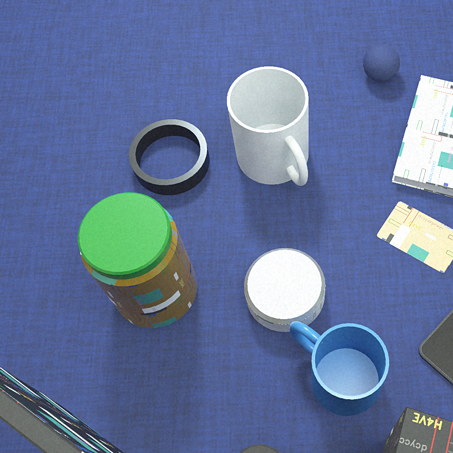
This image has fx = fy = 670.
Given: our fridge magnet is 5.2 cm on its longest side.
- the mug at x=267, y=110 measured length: 13.4 cm
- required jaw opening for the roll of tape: 9 cm
